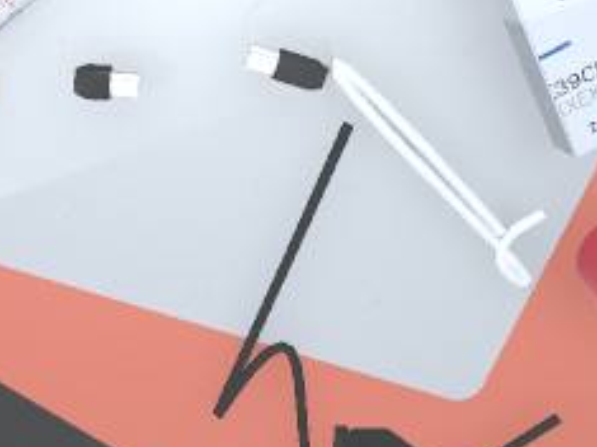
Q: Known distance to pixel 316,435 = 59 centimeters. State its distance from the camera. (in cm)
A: 59 centimeters.
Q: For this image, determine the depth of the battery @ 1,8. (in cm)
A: Around 44.5 centimeters.
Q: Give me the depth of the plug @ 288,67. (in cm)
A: Around 48.1 centimeters.
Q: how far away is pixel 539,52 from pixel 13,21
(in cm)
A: Around 32.4 centimeters.
